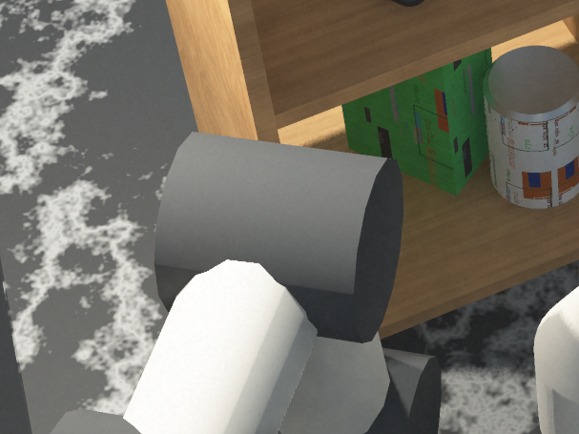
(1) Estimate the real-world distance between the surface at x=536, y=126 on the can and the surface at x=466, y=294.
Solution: 13.8 centimetres.
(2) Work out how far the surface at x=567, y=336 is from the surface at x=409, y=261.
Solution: 36.9 centimetres.
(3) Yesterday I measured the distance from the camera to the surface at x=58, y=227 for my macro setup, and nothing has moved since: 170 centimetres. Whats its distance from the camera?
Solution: 170 centimetres.
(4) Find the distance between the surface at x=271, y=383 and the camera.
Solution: 117.6 centimetres.
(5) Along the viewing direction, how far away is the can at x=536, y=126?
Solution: 155.3 centimetres.
